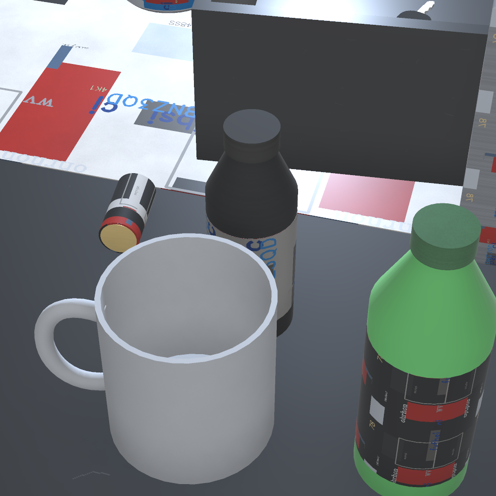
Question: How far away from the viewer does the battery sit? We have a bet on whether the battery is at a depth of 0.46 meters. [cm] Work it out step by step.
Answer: Actual span ≈ 2.5 cm
Edges: (109, 206), (146, 220)
Apparent span = √((146 - 109)² + (220 - 206)²) = 40 px
Focal length ≈ 1170 px
Distance from the camera = focal length · actual span / apparent span = 1170 · 2.5 / 40 = 73.1 cm
